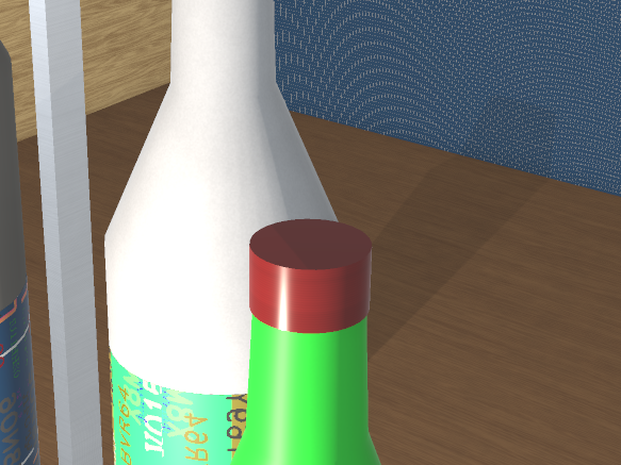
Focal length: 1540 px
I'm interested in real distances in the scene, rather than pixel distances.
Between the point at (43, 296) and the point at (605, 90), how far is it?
about 157.3 cm
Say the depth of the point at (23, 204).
about 401.6 cm
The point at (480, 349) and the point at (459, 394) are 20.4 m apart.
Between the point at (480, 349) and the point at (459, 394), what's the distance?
About 20.4 cm, going by the photo. Is 20.4 m a typo?
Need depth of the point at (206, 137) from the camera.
about 45.3 cm
